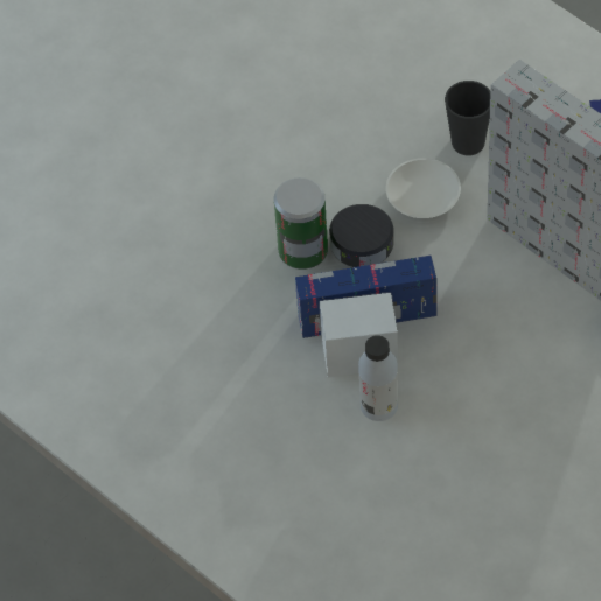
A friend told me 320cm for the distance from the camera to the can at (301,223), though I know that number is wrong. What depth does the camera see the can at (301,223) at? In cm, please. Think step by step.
Actual size ≈ 6.6 cm
Endpoints: (275, 225), (326, 221)
Size in pixels = √((326 - 275)² + (225 - 221)²) = 51 px
Focal length ≈ 2580 px
Depth = focal length · actual size / size in pixels = 2580 · 6.6 / 51 = 333.9 cm
